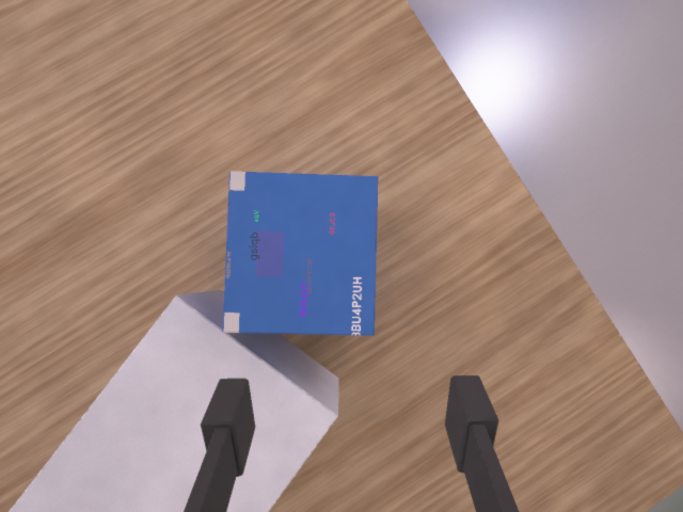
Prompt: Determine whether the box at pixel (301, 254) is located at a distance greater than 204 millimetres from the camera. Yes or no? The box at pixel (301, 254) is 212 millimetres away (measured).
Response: Yes

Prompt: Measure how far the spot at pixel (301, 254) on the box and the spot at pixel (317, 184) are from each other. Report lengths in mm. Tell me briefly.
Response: Straight line: 40 millimetres.

